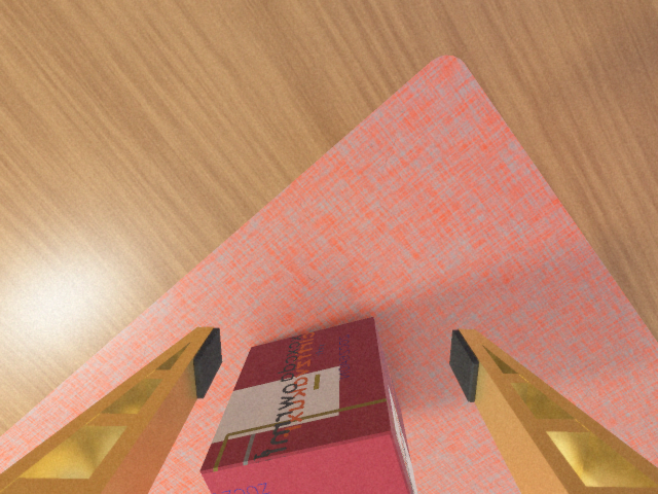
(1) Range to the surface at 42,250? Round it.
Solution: About 21cm.
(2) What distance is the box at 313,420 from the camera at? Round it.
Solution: About 15cm.
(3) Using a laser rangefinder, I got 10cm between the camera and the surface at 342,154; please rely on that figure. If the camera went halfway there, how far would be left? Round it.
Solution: 5cm.
